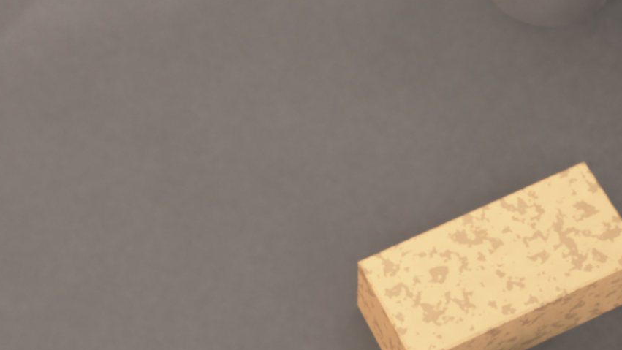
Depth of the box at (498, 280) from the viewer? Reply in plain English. The depth is 41.6 cm.
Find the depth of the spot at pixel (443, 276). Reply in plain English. Approximately 41.7 cm.
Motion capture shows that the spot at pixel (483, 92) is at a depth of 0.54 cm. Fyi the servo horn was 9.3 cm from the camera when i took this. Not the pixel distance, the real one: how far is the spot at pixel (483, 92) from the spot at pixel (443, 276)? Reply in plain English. I'd say 9 cm.
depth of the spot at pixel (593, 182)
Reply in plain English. About 43.1 cm from the camera.
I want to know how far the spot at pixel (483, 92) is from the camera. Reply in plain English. 0.54 cm can't be right. It looks like about 48.5 cm.
